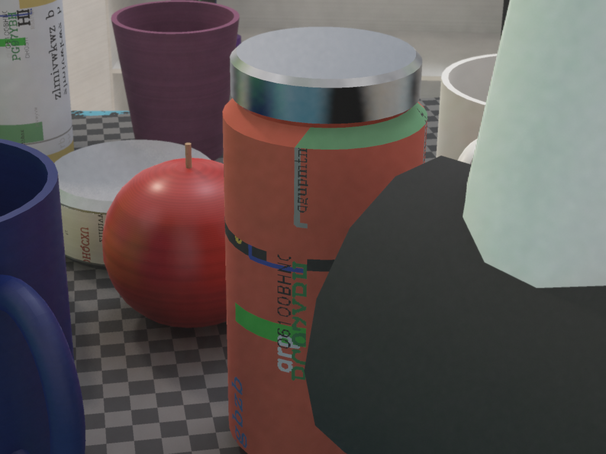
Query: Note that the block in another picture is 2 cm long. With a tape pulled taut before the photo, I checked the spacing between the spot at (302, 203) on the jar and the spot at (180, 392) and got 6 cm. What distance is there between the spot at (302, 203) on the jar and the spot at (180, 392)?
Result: 6 cm.
